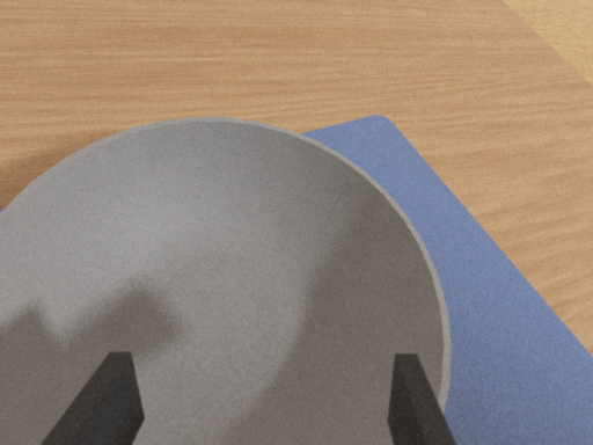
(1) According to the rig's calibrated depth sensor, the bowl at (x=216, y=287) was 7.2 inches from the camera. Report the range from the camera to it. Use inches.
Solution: 7.2 inches
